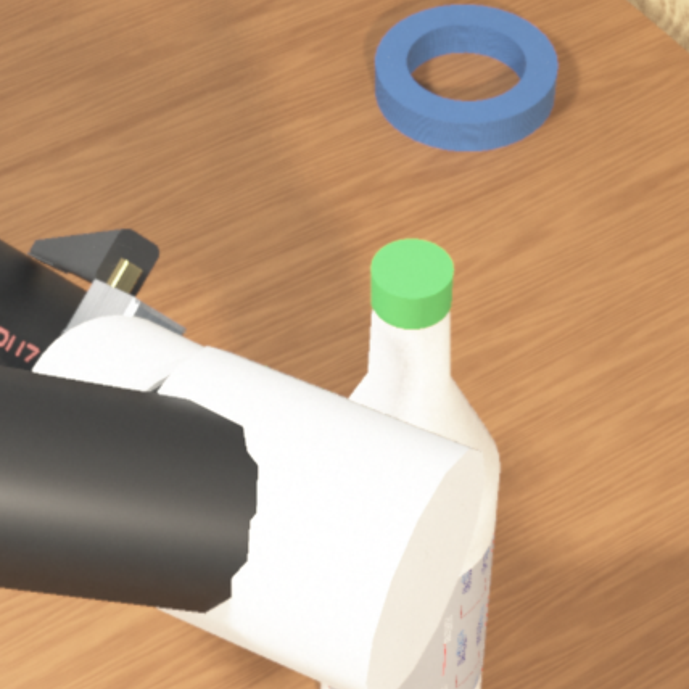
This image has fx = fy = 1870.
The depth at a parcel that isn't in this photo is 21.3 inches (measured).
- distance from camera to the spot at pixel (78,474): 20.7 inches
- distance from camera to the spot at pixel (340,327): 41.8 inches
